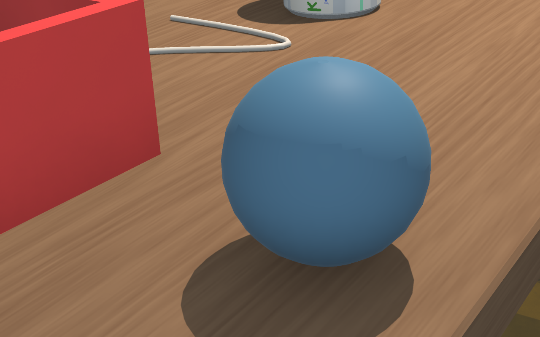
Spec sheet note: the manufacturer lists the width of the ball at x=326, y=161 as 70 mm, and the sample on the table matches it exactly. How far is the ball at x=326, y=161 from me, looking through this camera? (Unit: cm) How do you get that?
Actual span = 7.0 cm (given)
Edges: (228, 196), (425, 126)
Span in the image = √((425 - 228)² + (196 - 126)²) = 209 px
Focal length ≈ 840 px
Depth = focal length × actual span / span in the image = 840 × 7.0 / 209 = 28.1 cm
